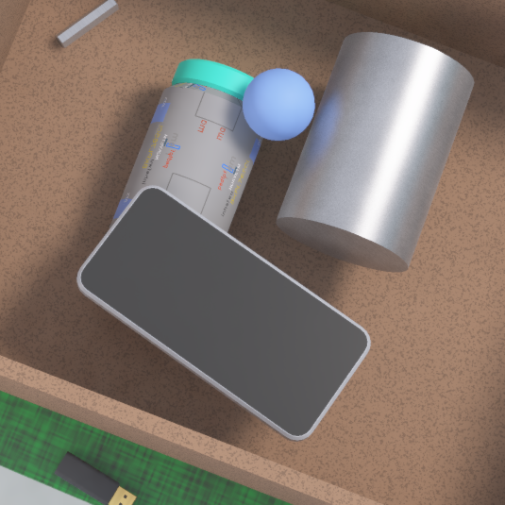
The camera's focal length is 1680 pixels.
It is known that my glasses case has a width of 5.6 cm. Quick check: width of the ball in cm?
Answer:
3.9
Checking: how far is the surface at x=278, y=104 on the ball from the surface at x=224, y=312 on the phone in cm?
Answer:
11.7
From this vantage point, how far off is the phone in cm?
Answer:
90.6
